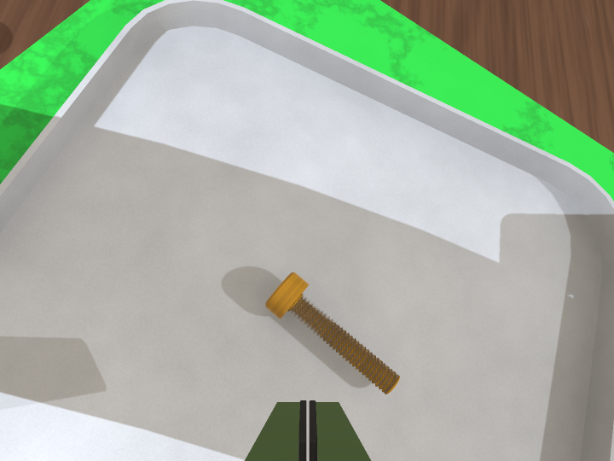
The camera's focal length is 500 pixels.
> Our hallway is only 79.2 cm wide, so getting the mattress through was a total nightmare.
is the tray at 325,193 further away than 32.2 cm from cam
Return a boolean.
false
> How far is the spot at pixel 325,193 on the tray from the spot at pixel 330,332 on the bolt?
approximately 7.1 cm
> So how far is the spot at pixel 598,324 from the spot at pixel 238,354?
approximately 17.8 cm
